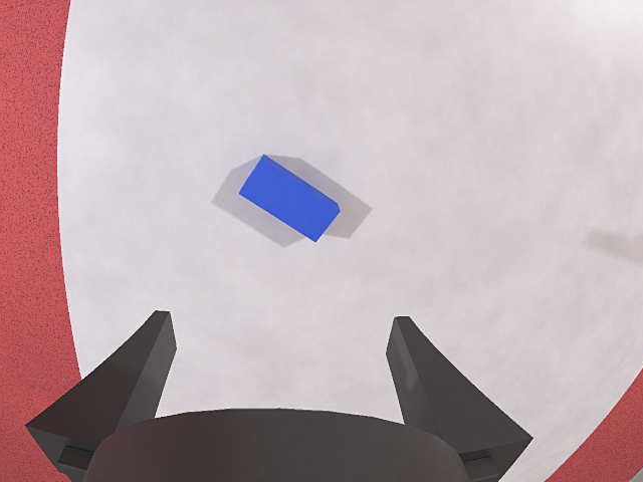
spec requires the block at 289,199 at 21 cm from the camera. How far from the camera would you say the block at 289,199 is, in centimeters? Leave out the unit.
27.7
